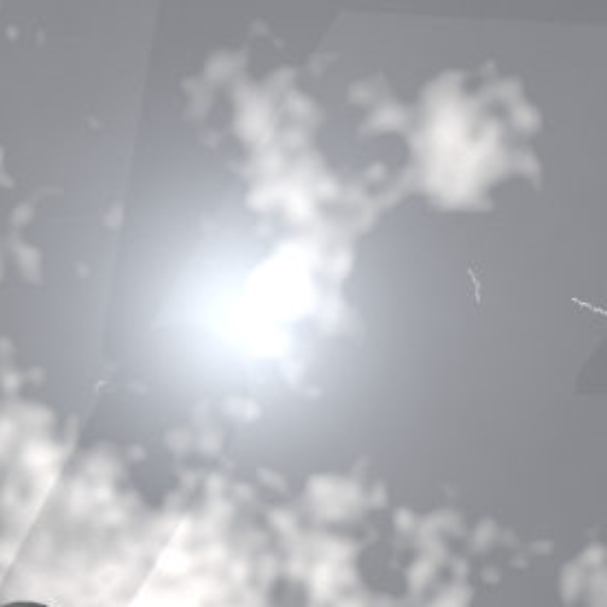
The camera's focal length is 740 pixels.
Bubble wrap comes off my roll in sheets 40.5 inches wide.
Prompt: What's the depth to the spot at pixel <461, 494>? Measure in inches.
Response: 5.6 inches

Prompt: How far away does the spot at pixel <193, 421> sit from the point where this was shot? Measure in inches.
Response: 5.5 inches

